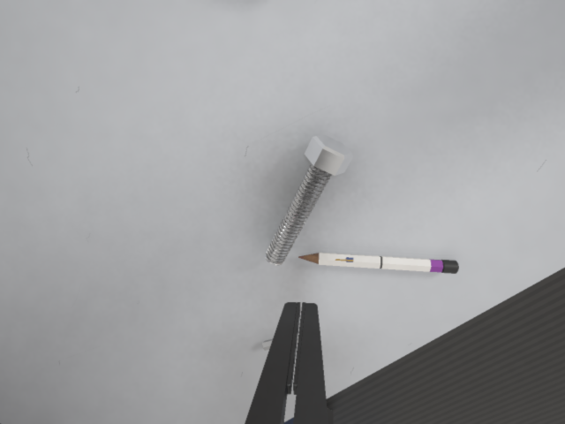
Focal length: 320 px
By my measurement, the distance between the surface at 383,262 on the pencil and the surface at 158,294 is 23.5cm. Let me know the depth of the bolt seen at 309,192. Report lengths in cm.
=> 24.6
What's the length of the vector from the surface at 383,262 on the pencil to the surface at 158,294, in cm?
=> 23.5
